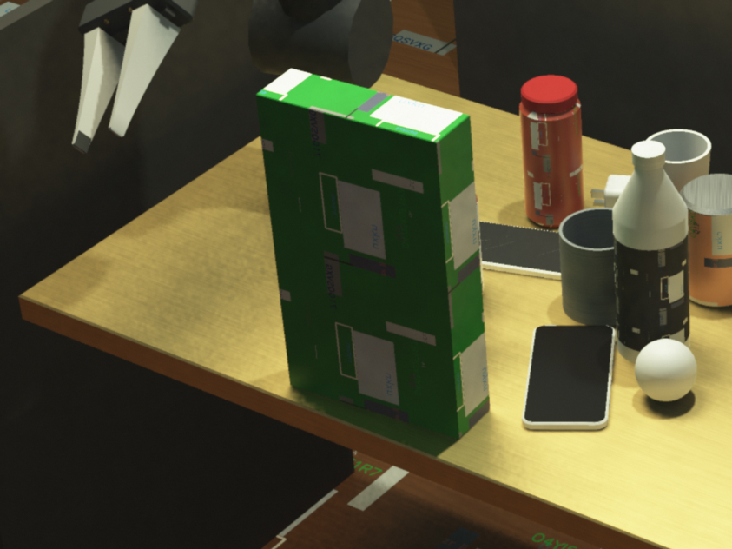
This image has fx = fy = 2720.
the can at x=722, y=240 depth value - 2.56 m
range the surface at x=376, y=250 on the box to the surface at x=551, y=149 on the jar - 0.36 m
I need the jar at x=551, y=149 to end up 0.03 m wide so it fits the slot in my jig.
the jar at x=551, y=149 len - 0.15 m
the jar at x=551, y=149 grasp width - 0.06 m
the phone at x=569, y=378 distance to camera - 2.5 m
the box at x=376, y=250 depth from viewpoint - 2.37 m
